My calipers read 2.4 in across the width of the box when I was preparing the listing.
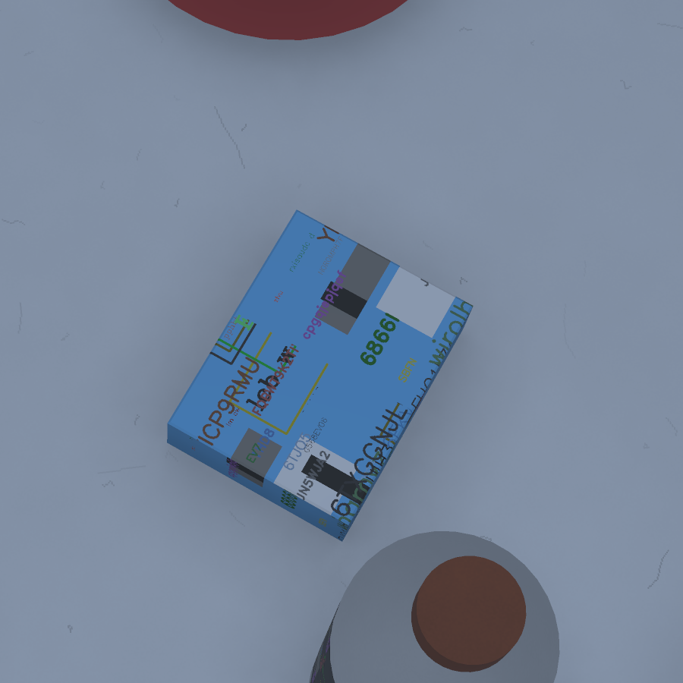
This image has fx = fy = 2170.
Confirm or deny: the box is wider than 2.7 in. no
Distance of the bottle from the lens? about 19.5 in
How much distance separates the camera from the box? about 25.2 in
